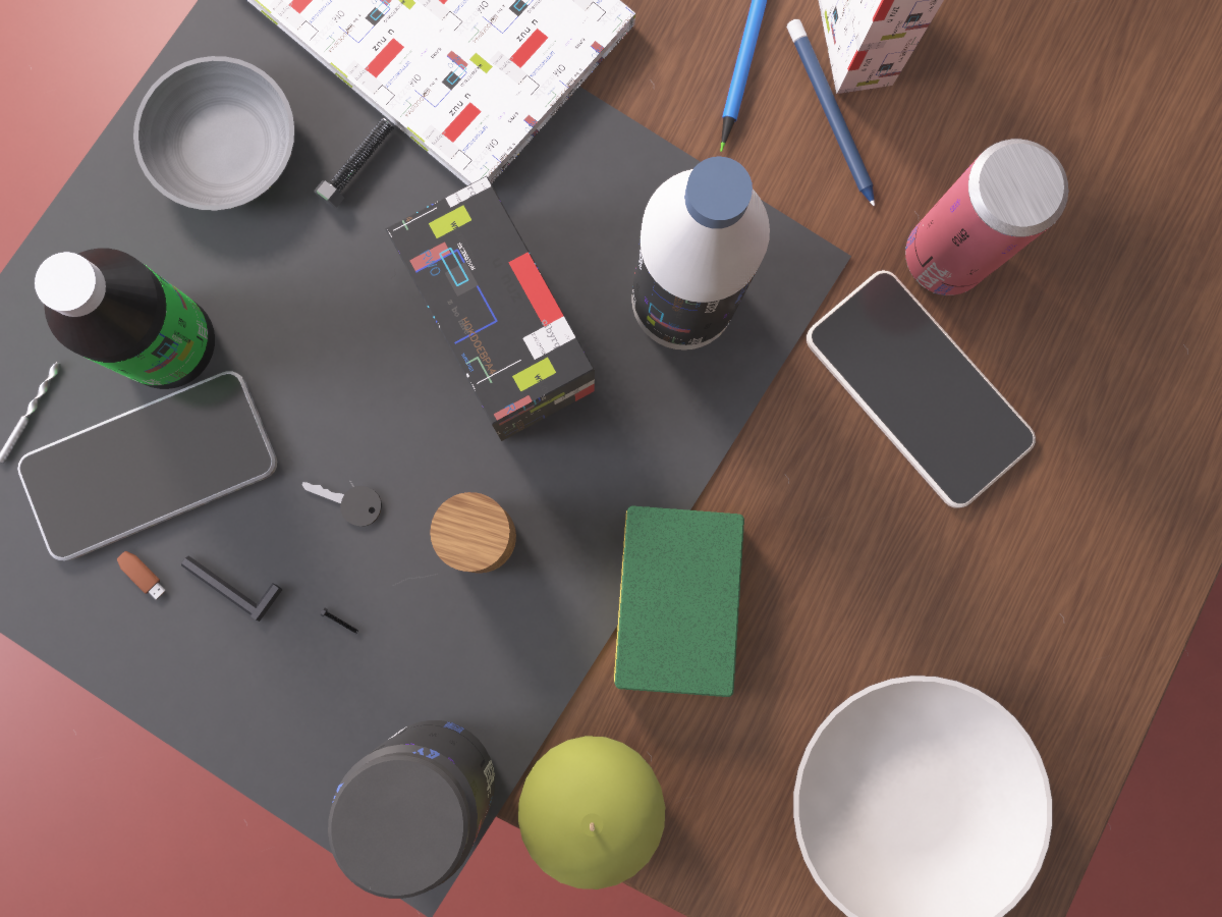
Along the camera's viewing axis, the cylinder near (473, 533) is 668 mm out.
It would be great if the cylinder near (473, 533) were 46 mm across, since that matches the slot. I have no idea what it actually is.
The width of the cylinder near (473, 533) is 47 mm.
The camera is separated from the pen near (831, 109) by 756 mm.
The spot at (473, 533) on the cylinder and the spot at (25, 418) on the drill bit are 294 mm apart.
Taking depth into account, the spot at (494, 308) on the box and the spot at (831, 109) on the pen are 262 mm apart.
